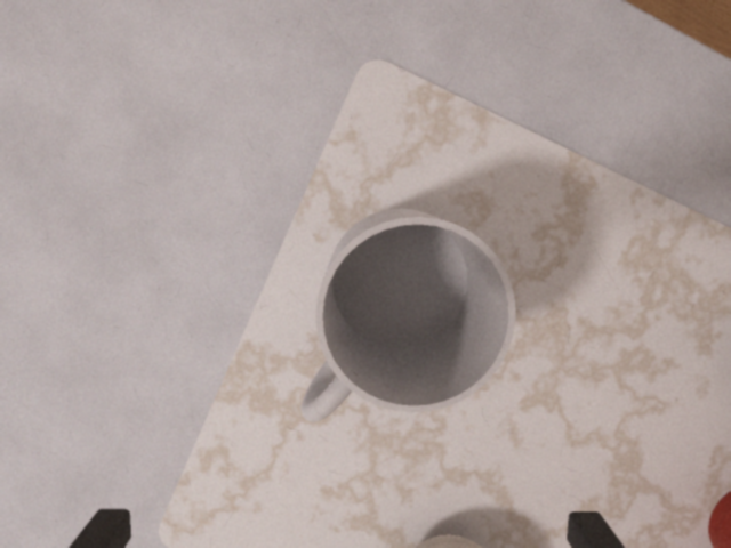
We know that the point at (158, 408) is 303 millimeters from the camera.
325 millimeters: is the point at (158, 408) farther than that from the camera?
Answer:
no
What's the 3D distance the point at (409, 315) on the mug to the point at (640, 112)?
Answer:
I get 159 millimeters.
